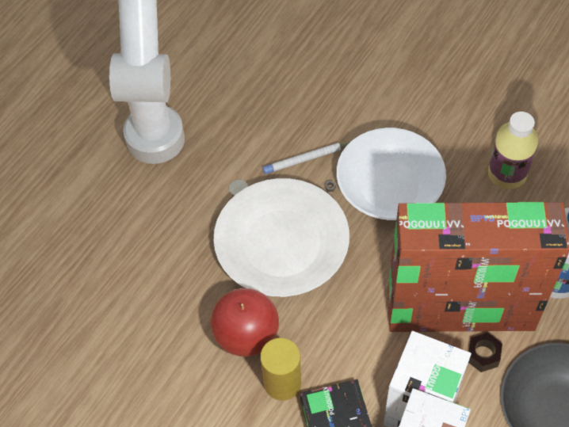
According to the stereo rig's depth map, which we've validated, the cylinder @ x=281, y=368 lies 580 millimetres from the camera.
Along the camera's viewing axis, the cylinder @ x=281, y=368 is 580 millimetres out.
